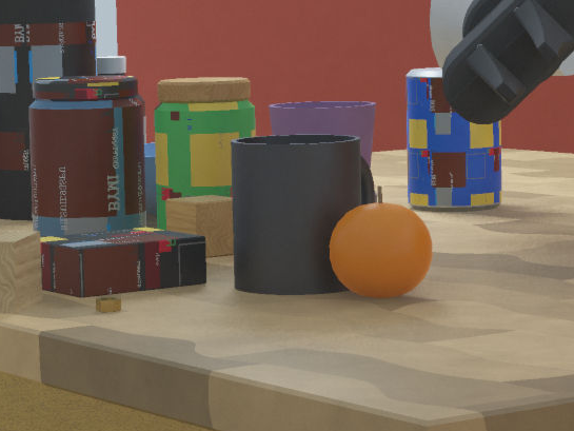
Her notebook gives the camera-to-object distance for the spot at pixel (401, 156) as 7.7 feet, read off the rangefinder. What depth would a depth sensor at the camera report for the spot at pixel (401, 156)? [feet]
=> 7.7 feet
